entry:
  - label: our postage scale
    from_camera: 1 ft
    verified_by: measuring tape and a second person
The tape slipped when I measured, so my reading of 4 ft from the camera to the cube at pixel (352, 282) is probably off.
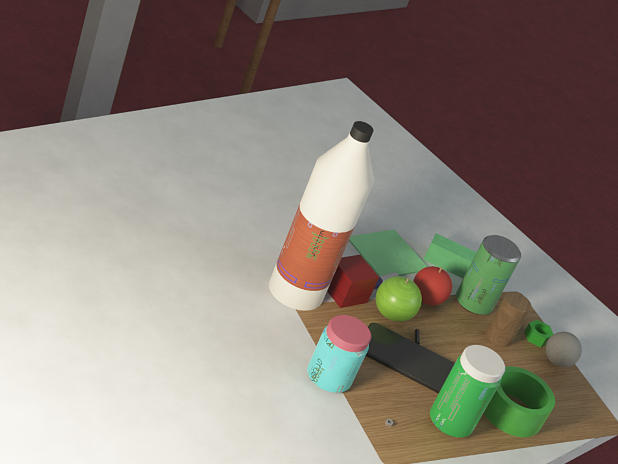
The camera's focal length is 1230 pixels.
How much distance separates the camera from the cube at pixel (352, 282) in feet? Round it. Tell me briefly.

6 ft from the camera.

